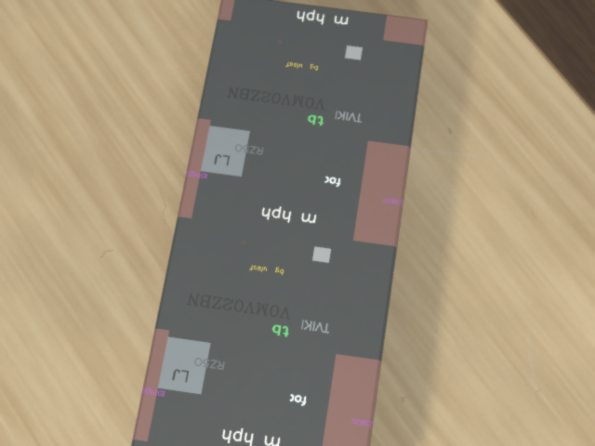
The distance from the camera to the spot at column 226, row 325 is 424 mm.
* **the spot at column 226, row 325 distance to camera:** 424 mm.
